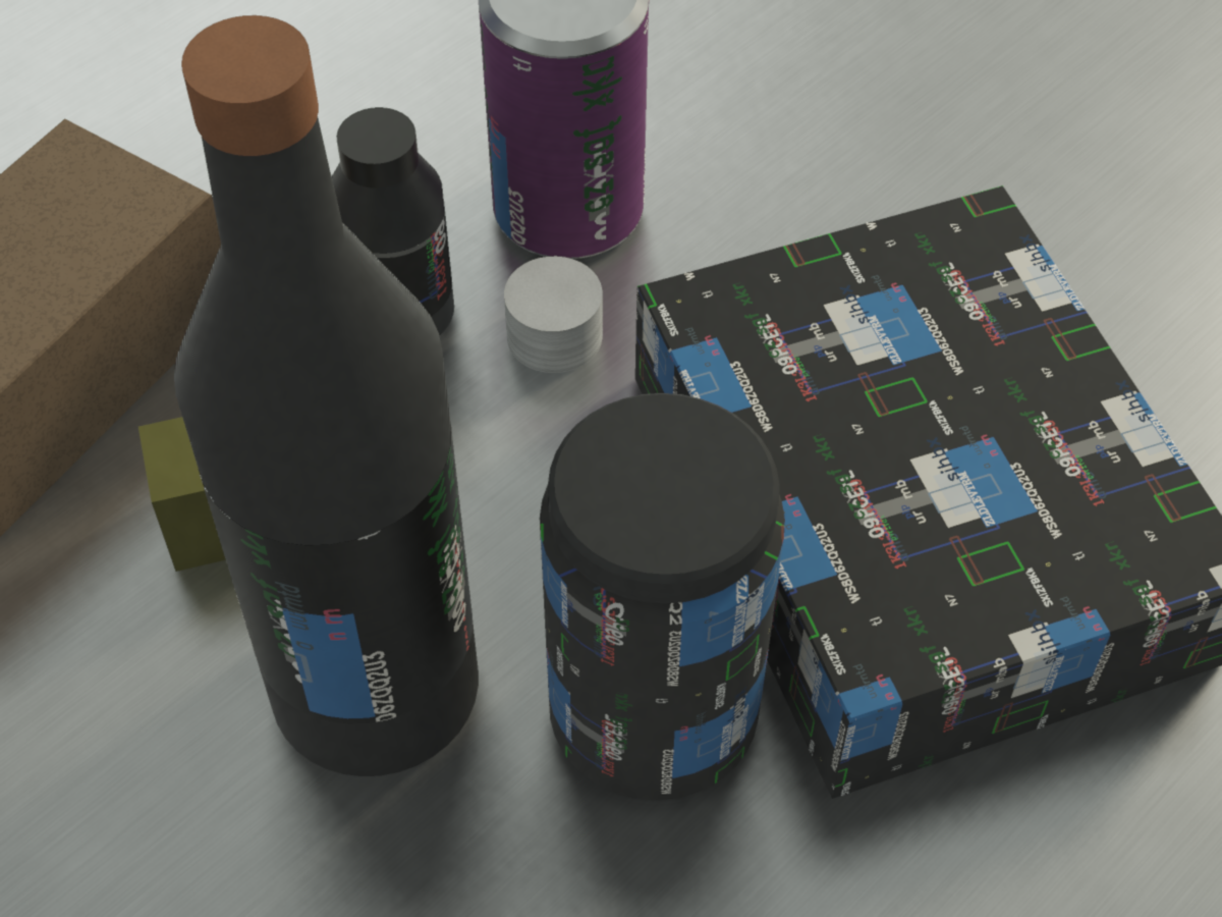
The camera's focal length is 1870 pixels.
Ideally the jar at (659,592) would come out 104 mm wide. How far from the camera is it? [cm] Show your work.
True size ≈ 7.2 cm
Endpoints: (544, 597), (775, 597)
Size in the image = 775 − 544 = 231 px
Depth = focal length × true size / size in the image = 1870 × 7.2 / 231 = 58.3 cm
